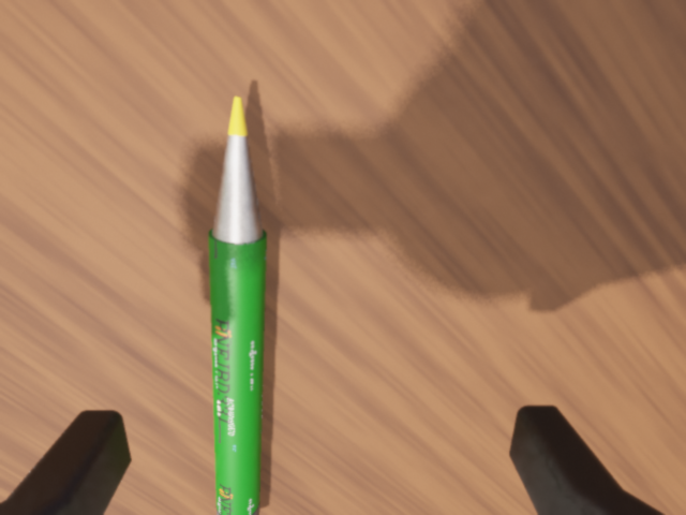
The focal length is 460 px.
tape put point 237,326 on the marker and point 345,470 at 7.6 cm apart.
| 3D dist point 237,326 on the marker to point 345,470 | 7.6 cm |
